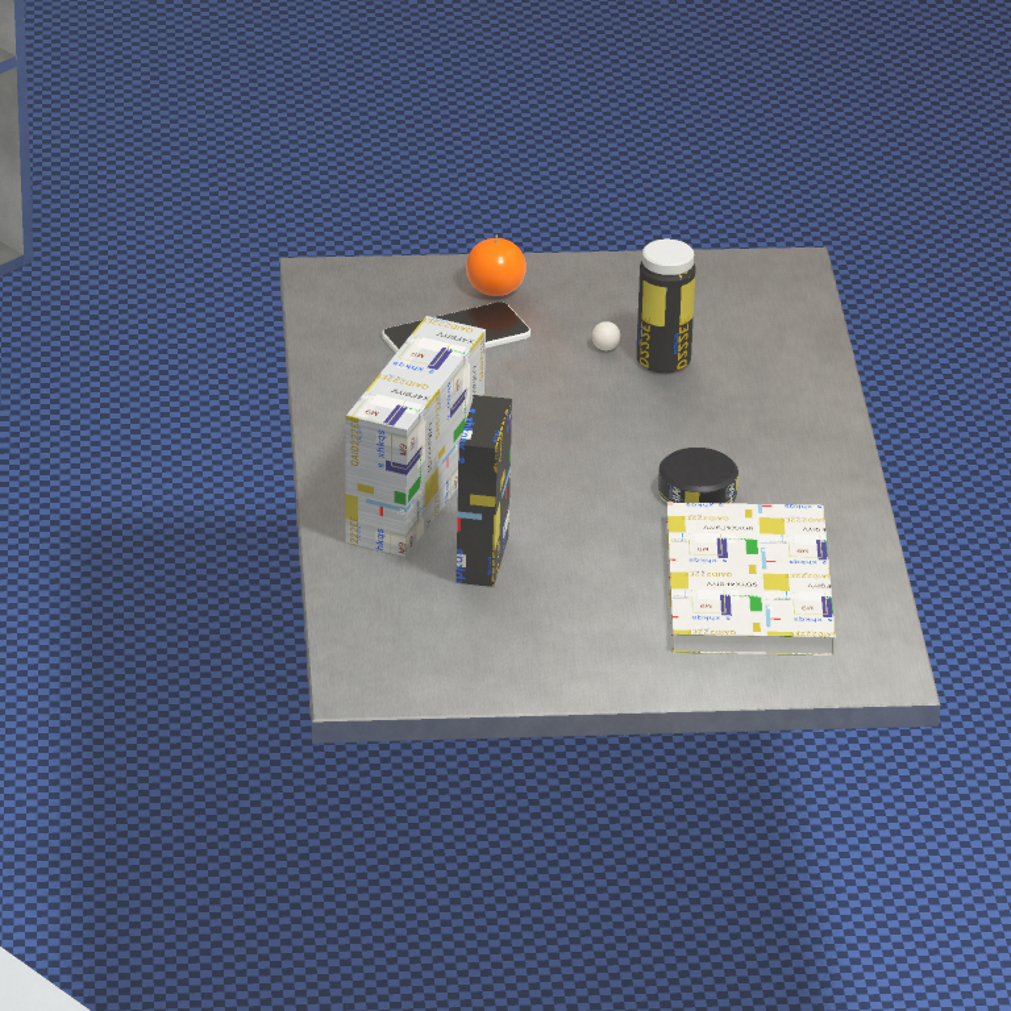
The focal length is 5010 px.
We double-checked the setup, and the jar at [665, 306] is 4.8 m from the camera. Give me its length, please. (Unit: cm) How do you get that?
Depth = 480.0 cm, as given
Edges: (663, 373), (668, 240)
Size in the image = sqrt((668 - 663)**2 + (373 - 240)**2) = 133 px
True size = depth * size in the image / focal length = 480.0 * 133 / 5010 = 12.7 cm
